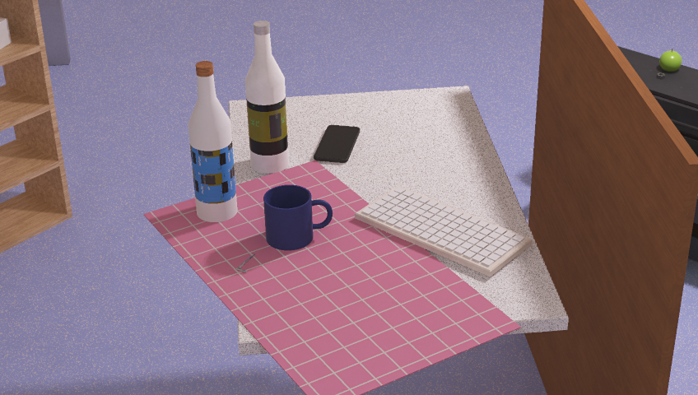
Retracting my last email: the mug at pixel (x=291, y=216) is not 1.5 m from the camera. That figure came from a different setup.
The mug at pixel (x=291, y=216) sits 2.1 m from the camera.
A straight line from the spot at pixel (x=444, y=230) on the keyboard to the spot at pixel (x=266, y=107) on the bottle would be 0.43 m long.
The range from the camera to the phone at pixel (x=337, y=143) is 2.46 m.
